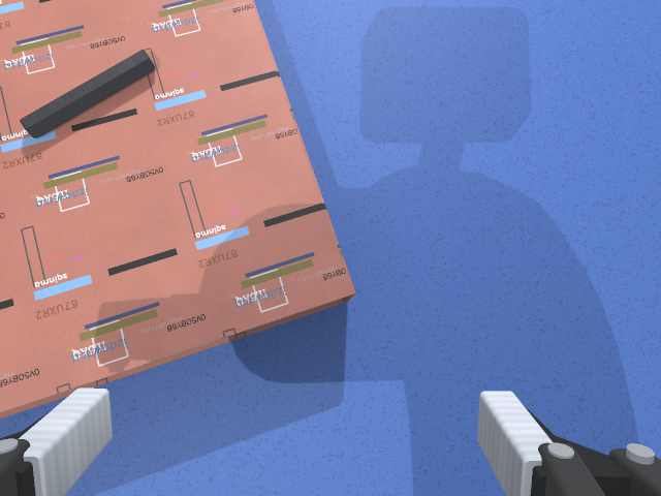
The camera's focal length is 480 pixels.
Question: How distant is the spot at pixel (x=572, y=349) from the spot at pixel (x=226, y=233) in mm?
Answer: Approximately 151 mm

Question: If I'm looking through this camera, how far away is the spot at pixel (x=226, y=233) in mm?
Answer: Approximately 172 mm

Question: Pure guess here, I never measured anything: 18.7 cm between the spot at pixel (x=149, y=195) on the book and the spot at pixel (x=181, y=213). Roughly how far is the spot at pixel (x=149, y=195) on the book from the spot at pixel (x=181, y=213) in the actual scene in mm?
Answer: Approximately 13 mm

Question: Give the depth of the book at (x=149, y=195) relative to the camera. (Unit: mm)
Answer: Approximately 173 mm

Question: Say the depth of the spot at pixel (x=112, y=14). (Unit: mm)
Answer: Approximately 187 mm

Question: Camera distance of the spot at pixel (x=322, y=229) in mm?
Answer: Approximately 174 mm

